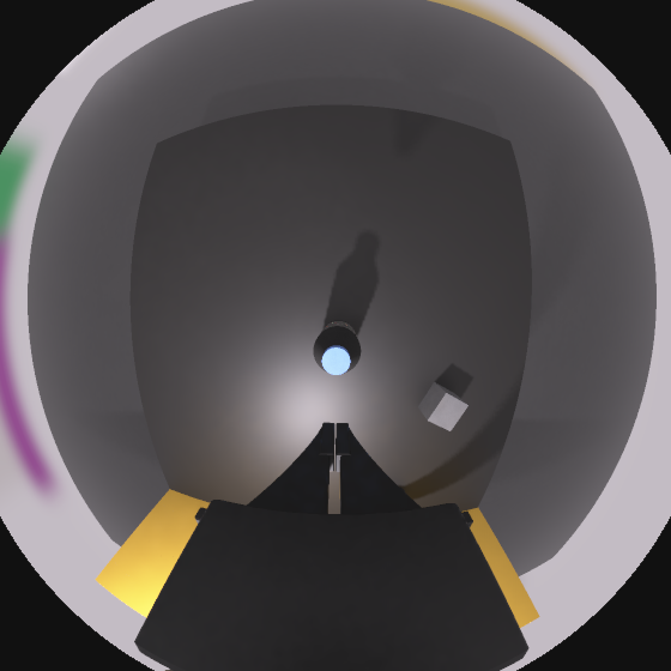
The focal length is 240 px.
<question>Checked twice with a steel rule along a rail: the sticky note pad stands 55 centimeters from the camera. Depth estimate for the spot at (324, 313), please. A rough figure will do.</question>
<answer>Around 42 centimeters.</answer>
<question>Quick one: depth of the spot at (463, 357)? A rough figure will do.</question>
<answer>It's 42 centimeters away.</answer>
